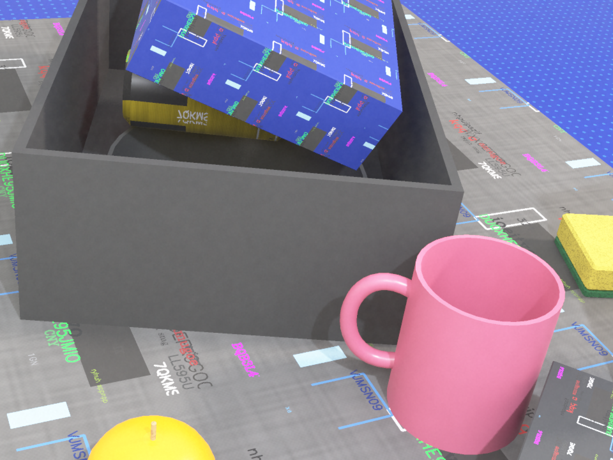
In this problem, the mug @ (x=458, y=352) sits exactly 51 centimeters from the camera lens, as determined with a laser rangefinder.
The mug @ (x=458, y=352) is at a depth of 51 centimeters.
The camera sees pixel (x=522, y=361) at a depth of 51.3 centimeters.
